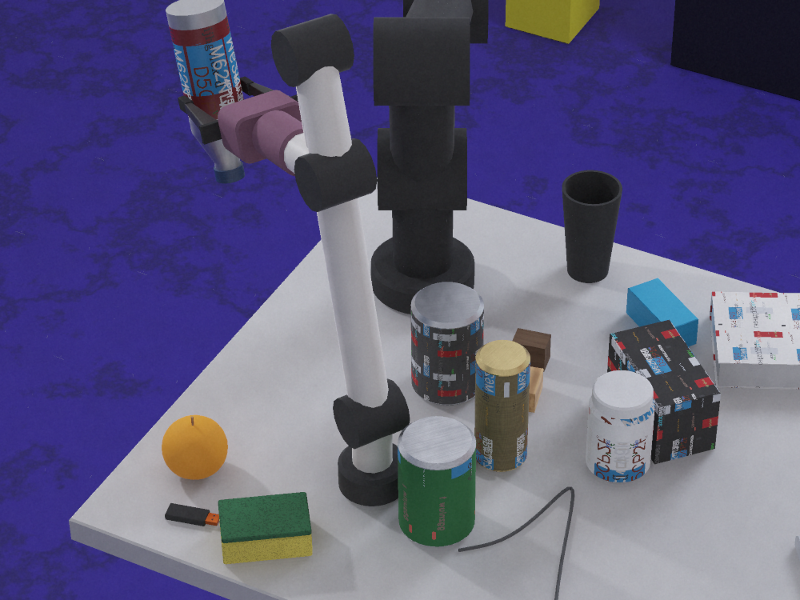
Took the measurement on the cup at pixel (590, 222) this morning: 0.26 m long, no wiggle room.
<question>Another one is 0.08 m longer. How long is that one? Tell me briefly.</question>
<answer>It works out to 0.34 m.</answer>
